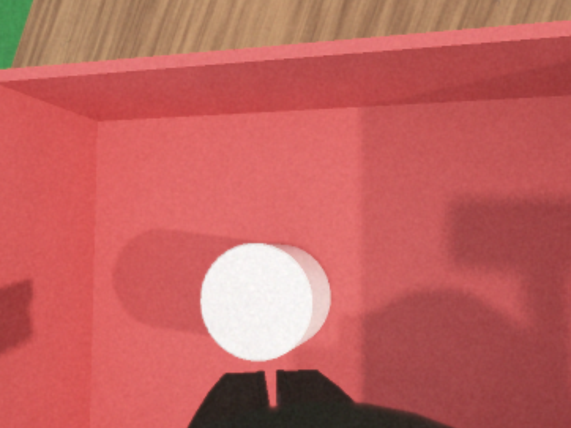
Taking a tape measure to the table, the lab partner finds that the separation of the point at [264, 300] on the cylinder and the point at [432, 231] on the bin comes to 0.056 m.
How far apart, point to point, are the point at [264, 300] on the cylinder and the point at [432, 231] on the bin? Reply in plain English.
Straight line: 0.056 m.
